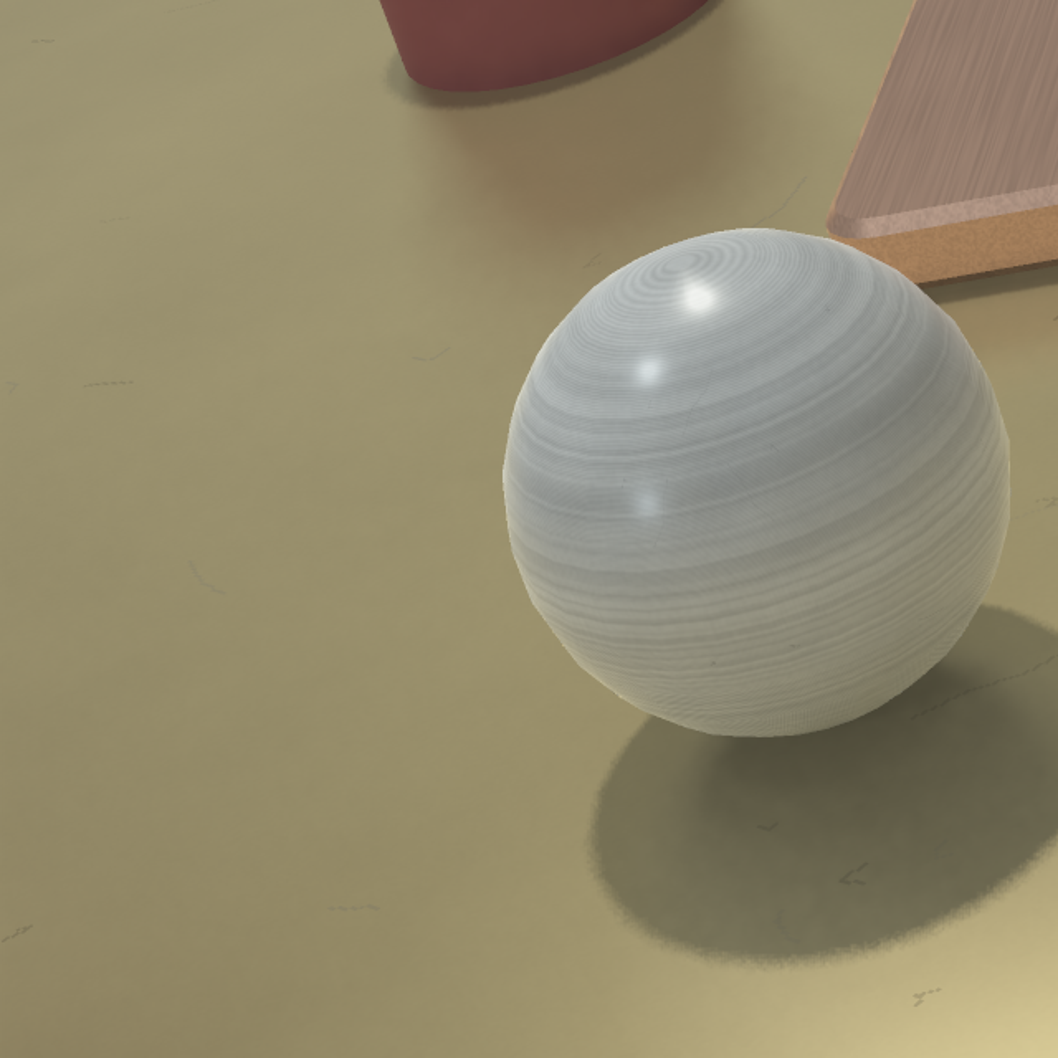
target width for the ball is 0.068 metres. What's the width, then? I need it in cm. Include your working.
Distance ≈ 40.6 cm
Edge pixels: (503, 482), (1009, 482)
Span in pixels = 1009 − 503 = 506 px
Focal length ≈ 3720 px
Actual span = distance × span in pixels ÷ focal length = 40.6 × 506 ÷ 3720 = 5.5 cm
